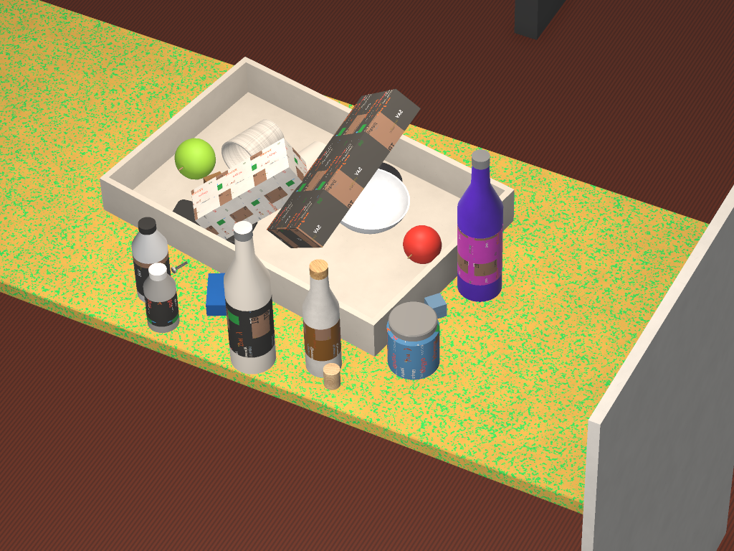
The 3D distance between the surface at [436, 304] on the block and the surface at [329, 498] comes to 3 feet.
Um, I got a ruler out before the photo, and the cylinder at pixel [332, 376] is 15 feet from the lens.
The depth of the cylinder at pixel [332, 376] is 15 feet.
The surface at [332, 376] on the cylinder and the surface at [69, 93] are 3 feet apart.
